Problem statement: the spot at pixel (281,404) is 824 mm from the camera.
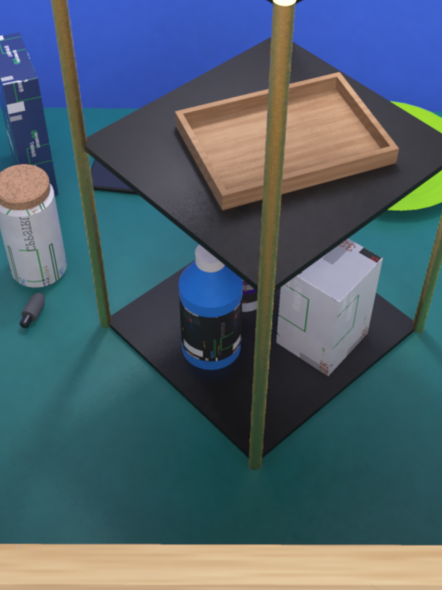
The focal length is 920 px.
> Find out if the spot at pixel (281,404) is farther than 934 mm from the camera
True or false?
false
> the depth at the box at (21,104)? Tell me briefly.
Seen from the camera, the box at (21,104) lies at a depth of 899 mm.
